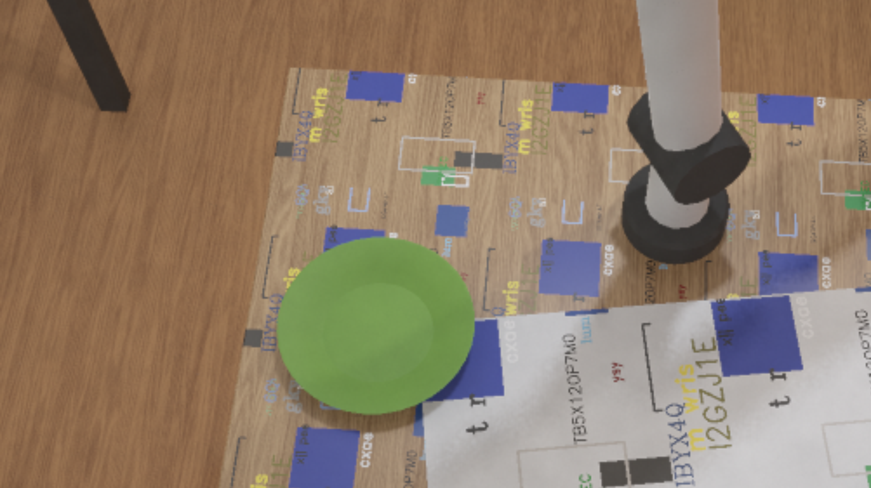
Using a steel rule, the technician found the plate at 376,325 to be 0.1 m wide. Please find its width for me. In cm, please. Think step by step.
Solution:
True size = 10.0 cm (as stated)
Answer: 10.0 cm
